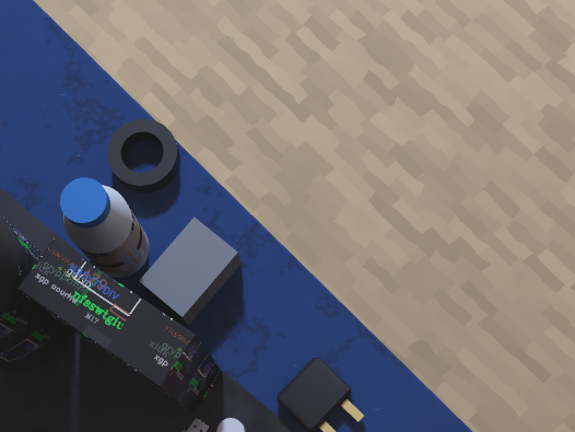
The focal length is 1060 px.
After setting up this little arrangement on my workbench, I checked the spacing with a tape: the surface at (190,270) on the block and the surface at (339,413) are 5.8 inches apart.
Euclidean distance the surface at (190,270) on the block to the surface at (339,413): 5.8 inches
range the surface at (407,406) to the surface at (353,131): 36.1 inches
